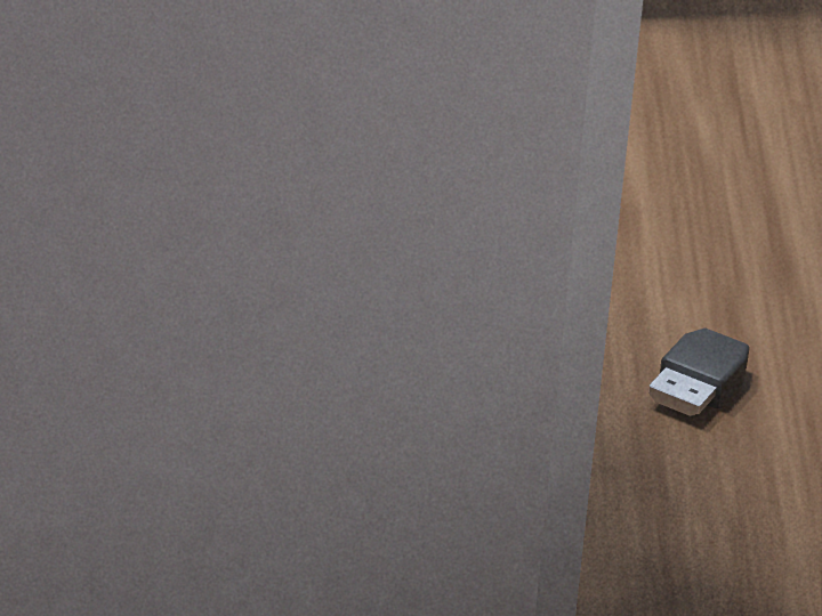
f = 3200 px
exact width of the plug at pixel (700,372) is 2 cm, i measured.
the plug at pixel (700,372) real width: 2 cm
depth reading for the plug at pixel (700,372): 79.9 cm
